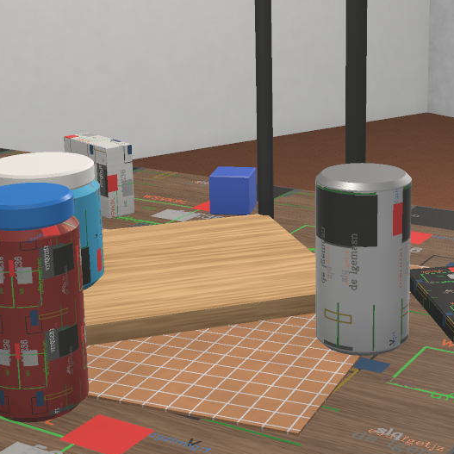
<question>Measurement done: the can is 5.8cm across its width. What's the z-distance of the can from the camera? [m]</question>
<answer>0.603</answer>
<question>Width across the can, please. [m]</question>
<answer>0.058</answer>
